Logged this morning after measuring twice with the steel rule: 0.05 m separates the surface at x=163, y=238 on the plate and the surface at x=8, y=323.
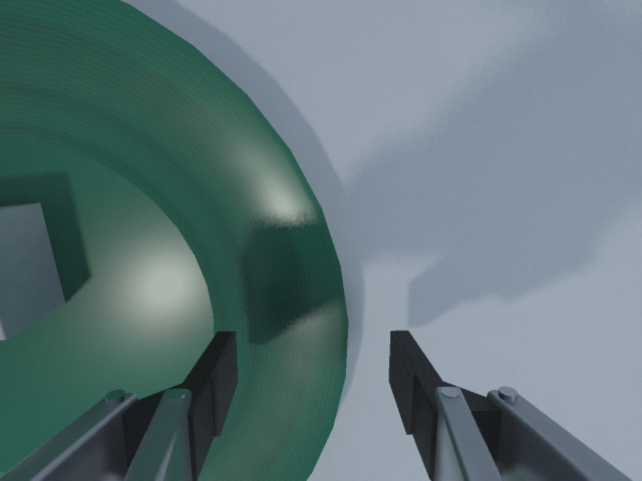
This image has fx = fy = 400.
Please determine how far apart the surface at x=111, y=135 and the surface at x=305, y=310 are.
0.086 m

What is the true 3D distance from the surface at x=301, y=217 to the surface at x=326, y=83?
Straight line: 0.047 m.

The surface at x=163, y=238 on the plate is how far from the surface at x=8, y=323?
I get 0.05 m.

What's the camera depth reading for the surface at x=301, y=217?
0.128 m from the camera.

